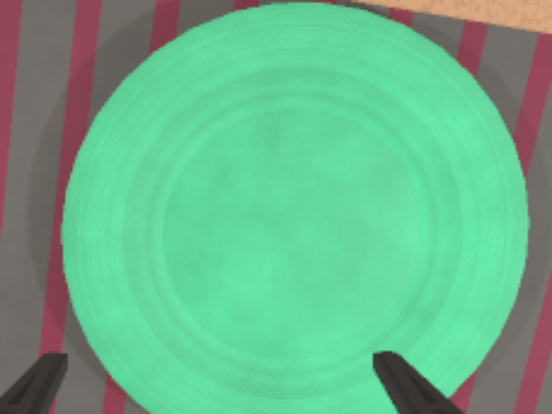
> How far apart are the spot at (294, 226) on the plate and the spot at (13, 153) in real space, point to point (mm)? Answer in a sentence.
The straight-line distance between the spot at (294, 226) on the plate and the spot at (13, 153) is 171 mm.
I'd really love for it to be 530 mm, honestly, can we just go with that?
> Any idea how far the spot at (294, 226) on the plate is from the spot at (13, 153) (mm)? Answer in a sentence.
The direct distance between the spot at (294, 226) on the plate and the spot at (13, 153) works out to 171 mm.
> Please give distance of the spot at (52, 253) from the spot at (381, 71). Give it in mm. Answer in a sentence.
A straight line from the spot at (52, 253) to the spot at (381, 71) would be 219 mm long.
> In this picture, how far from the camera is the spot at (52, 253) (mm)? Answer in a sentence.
The distance from the camera to the spot at (52, 253) is 406 mm.
